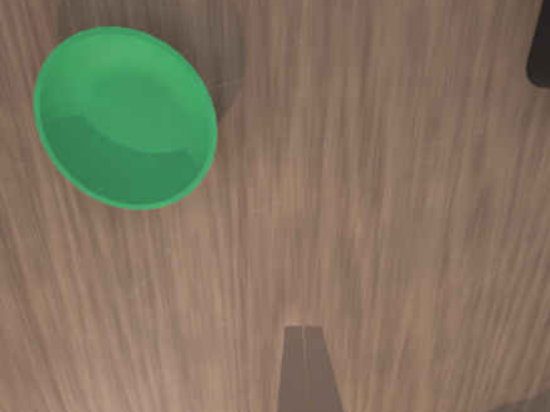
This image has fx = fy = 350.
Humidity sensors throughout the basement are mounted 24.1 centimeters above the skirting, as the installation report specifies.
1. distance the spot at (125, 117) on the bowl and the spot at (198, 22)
approx. 6.2 centimeters
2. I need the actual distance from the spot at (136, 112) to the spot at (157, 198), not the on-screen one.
approx. 4.6 centimeters
